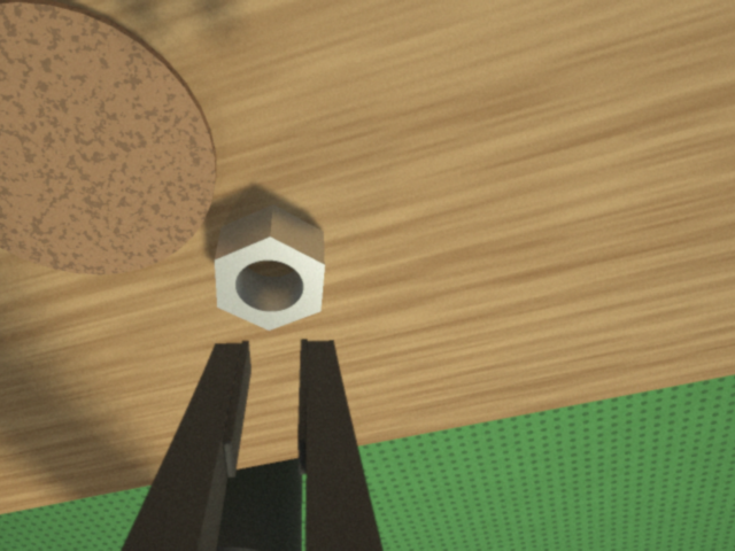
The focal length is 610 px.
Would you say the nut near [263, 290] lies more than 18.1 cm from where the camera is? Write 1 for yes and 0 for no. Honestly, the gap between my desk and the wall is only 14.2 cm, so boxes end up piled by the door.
1
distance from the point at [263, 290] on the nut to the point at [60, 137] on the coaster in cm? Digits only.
8.9
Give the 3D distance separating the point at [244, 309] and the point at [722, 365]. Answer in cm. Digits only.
22.3
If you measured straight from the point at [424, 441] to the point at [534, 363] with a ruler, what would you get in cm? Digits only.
120.5
